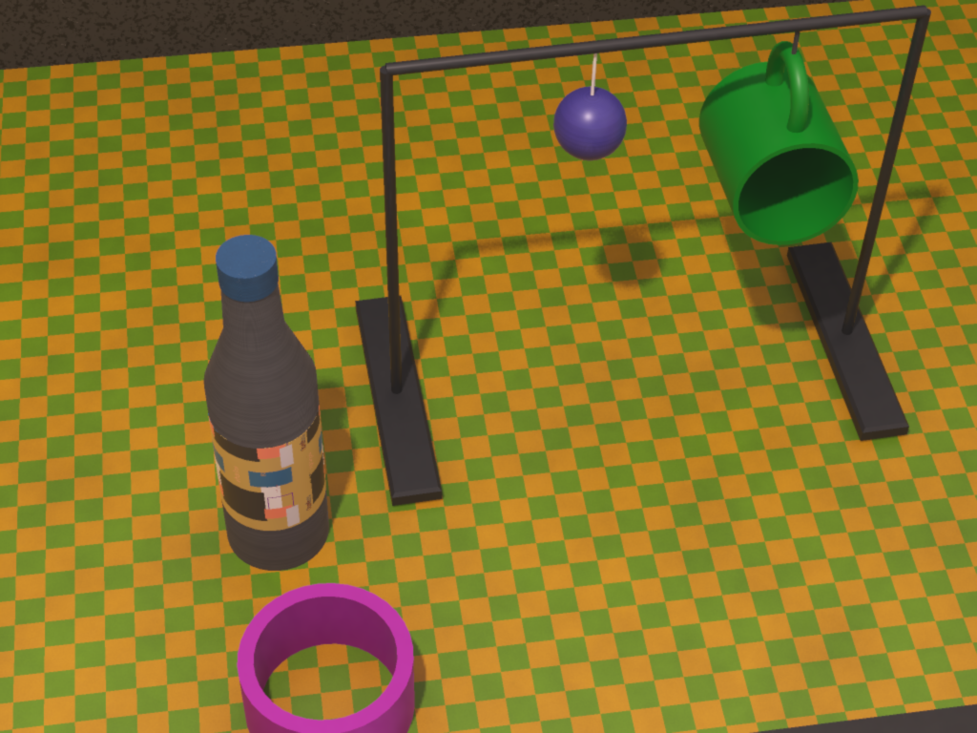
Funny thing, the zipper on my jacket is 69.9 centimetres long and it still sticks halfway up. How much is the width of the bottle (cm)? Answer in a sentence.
I'd put it at 5.9 centimetres.
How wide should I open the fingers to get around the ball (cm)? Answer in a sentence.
I'd say 3.9 centimetres.
